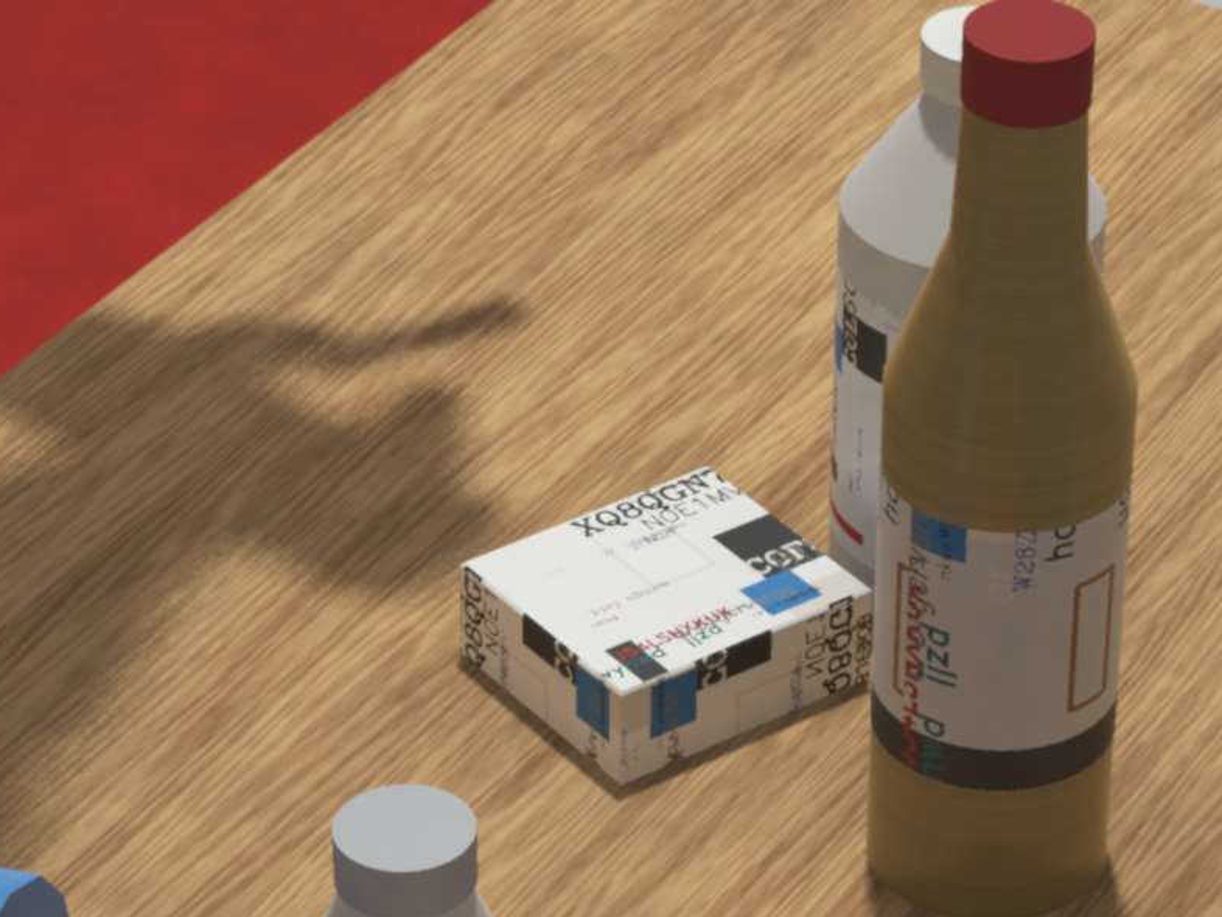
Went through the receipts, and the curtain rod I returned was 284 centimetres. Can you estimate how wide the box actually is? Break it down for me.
Distance ≈ 133.1 cm
Edges: (506, 689), (821, 553)
Size in pixels = sqrt((821 - 506)^2 + (689 - 553)^2) = 343 px
Focal length ≈ 5170 px
Real size = distance * size in pixels / focal length = 133.1 * 343 / 5170 = 8.8 cm
